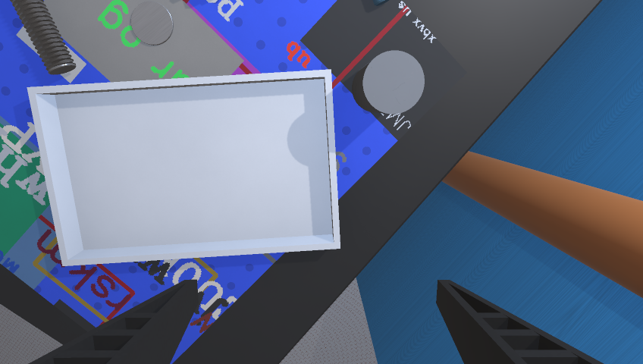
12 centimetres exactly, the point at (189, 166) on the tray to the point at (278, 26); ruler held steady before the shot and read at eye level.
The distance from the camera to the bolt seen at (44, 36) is 25.3 centimetres.
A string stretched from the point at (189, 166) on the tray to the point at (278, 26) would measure 12 centimetres.
